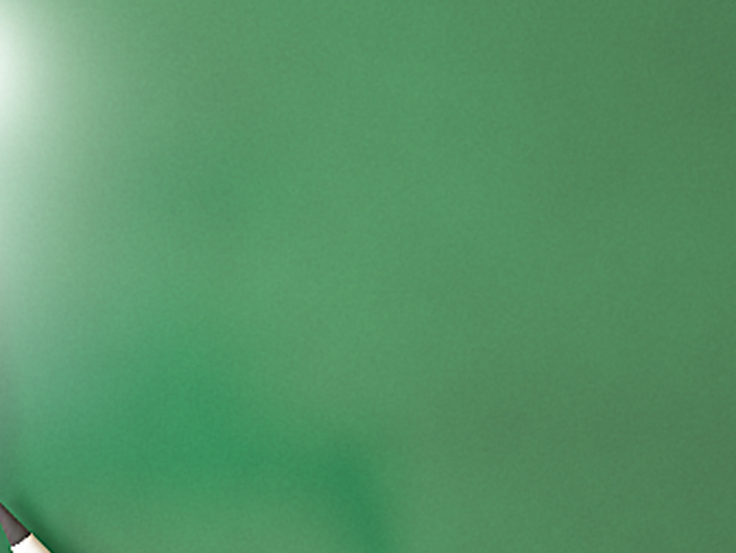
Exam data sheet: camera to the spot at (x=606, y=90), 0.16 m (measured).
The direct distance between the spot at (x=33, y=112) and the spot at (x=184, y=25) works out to 0.026 m.
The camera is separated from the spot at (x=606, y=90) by 0.16 m.
